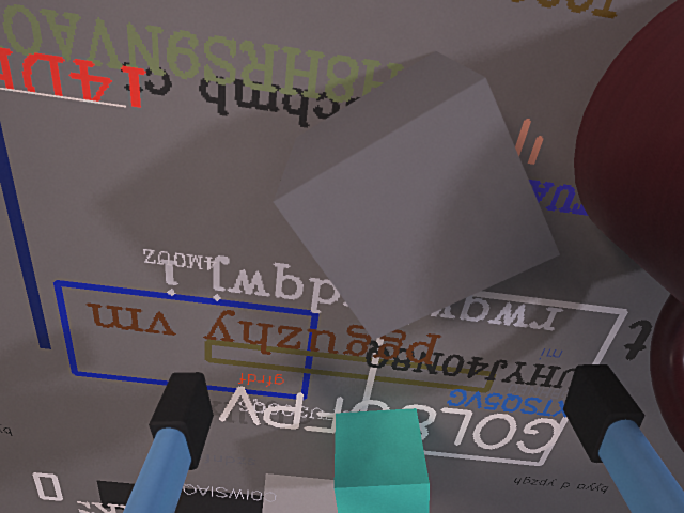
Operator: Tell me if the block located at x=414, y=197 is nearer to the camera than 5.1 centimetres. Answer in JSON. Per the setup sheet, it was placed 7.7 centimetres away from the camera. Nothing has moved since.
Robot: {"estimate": false}
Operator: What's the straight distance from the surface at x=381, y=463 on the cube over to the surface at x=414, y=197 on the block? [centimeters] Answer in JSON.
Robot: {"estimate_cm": 10.2}
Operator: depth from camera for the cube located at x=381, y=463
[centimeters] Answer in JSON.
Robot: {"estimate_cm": 14.4}
